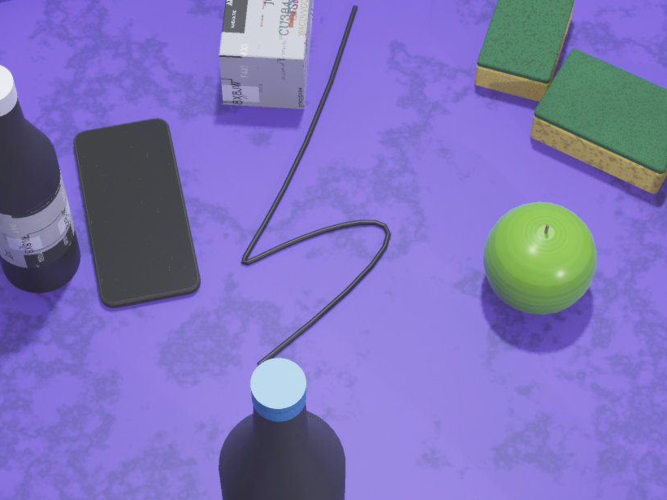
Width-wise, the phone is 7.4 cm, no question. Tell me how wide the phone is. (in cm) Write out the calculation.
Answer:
Actual size ≈ 7.4 cm, as given
There's nothing to calculate: the width is 7.4 cm.
